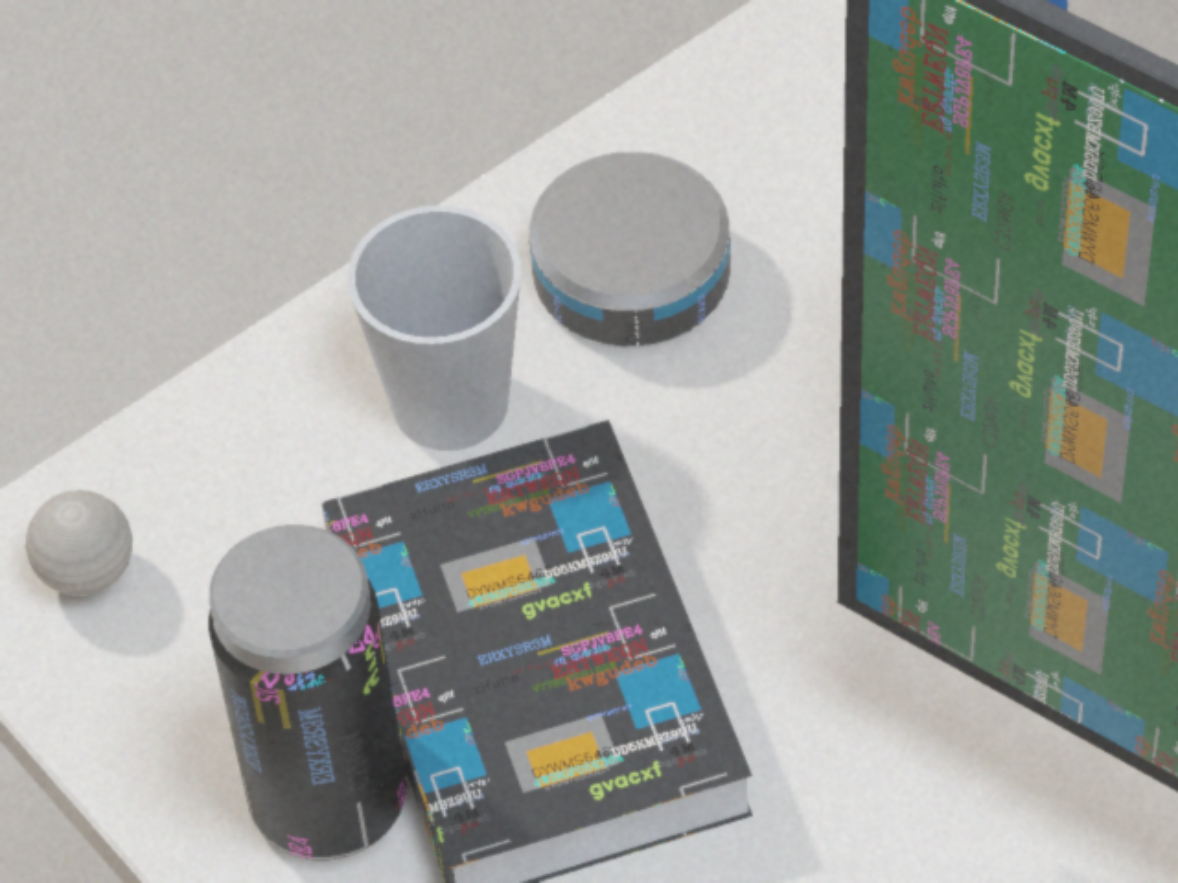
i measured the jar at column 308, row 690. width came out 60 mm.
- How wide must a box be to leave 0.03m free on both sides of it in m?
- 0.12m
